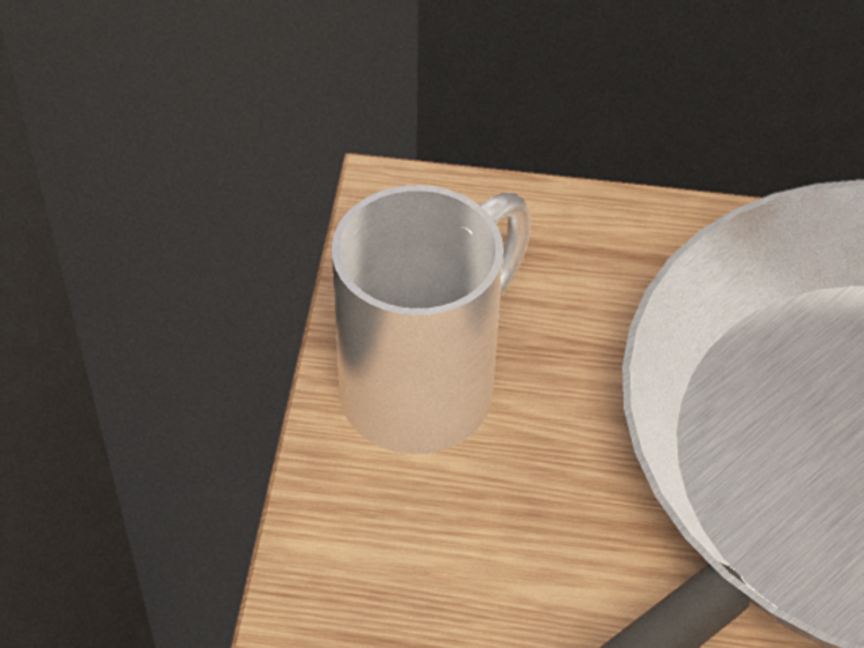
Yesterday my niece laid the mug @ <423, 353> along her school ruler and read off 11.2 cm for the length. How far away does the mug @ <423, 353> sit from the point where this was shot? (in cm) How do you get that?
Real span = 11.2 cm, as given
Edges: (412, 452), (435, 187)
Apparent span = √((435 − 412)² + (452 − 187)²) = 266 px
Focal length ≈ 1660 px
Depth = focal length × real span / apparent span = 1660 × 11.2 / 266 = 69.9 cm
